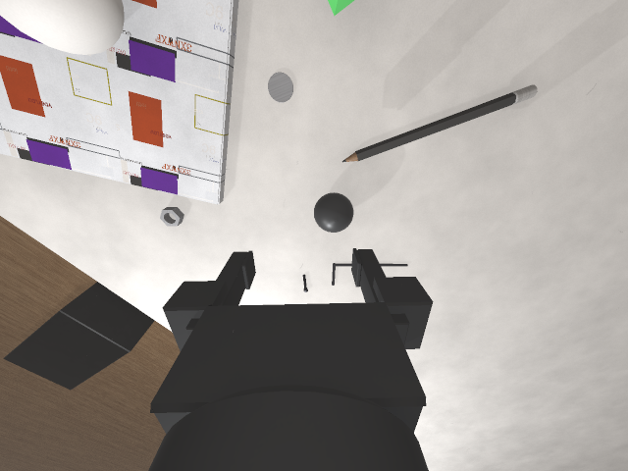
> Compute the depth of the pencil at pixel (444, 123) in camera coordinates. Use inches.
Depth: 6.7 inches.
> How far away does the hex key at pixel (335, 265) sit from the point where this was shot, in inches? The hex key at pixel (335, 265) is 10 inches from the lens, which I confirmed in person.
10 inches, as you mentioned.
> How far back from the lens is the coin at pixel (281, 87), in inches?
Depth: 7 inches.
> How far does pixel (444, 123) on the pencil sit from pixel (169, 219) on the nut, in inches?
It comes to 10.5 inches.
